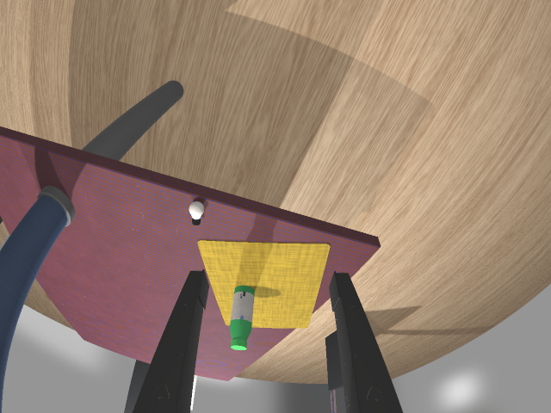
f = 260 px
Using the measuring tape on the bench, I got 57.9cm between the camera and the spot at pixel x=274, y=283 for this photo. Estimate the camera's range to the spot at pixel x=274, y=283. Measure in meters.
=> 0.579 m.
